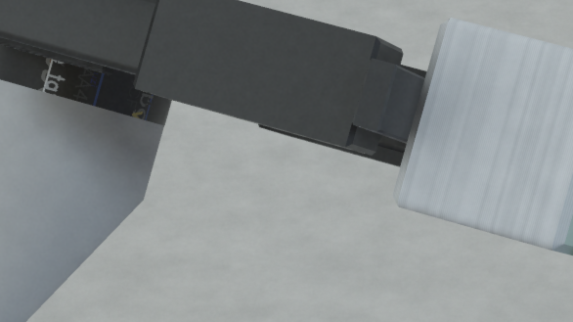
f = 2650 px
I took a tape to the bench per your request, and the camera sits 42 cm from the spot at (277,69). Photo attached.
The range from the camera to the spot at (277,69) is 42 cm.
